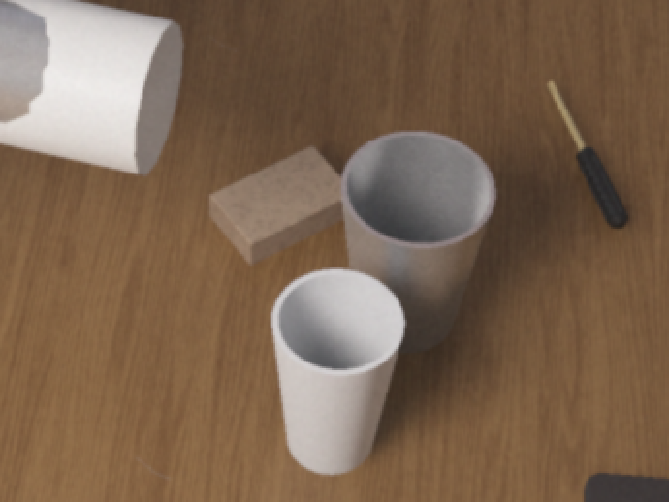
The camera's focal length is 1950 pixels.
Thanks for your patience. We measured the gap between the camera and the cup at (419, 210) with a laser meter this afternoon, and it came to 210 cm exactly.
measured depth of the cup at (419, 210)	210 cm
